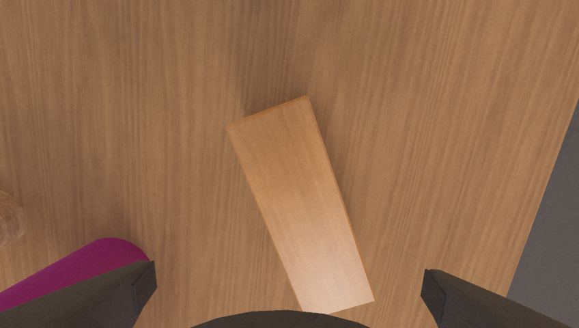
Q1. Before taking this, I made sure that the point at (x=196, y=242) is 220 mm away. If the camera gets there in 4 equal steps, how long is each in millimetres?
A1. It works out to 55 mm.

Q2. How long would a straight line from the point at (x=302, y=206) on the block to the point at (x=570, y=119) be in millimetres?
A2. I get 197 mm.

